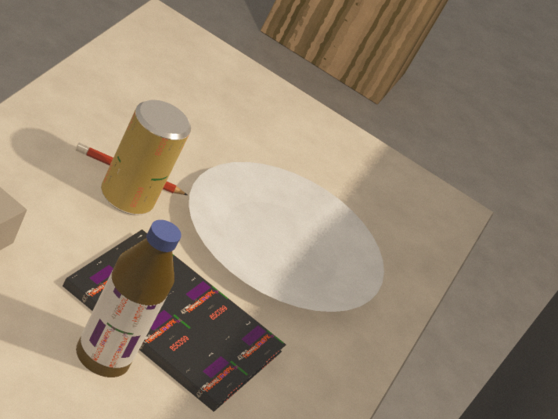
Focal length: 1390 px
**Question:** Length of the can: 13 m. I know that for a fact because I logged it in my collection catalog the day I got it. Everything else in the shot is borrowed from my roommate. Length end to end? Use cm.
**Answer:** About 13 cm, going by the photo. Is 13 m a typo?

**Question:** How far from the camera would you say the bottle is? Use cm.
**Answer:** Approximately 131 cm.

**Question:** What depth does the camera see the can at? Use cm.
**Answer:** Approximately 153 cm.

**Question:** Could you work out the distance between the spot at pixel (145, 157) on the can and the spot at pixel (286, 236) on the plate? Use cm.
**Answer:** Approximately 23 cm.

